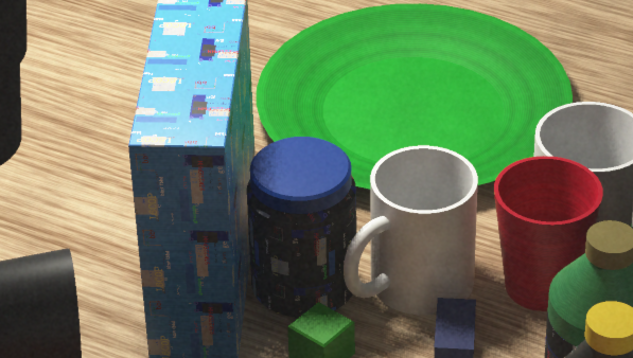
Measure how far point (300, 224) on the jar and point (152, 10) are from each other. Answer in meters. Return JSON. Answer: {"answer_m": 0.41}
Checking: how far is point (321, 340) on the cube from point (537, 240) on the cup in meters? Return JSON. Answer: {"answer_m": 0.16}
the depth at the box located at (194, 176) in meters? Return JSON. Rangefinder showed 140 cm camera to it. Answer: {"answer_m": 1.4}
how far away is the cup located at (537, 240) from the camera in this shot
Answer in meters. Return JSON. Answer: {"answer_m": 1.49}
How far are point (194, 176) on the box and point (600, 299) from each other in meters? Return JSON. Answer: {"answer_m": 0.28}
